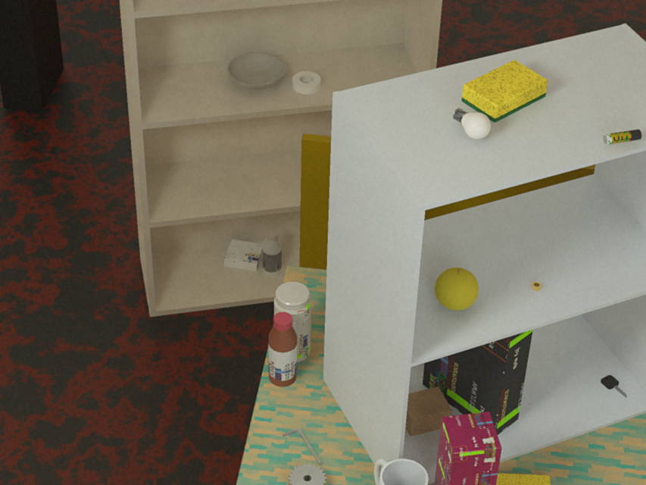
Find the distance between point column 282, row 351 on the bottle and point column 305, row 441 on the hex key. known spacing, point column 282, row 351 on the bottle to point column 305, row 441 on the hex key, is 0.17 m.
0.17 m.
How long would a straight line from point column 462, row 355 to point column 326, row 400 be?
0.28 m.
